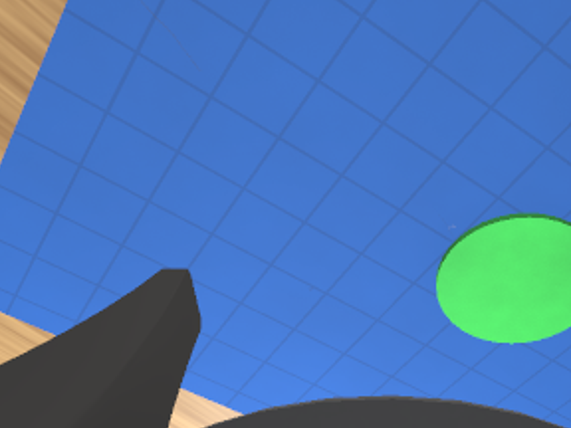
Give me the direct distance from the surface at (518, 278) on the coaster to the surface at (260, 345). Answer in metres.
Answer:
0.154
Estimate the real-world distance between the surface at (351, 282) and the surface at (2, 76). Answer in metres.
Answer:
0.187
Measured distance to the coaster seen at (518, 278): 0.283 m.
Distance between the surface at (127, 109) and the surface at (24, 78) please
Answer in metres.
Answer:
0.044
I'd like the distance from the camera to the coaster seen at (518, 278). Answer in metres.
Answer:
0.283
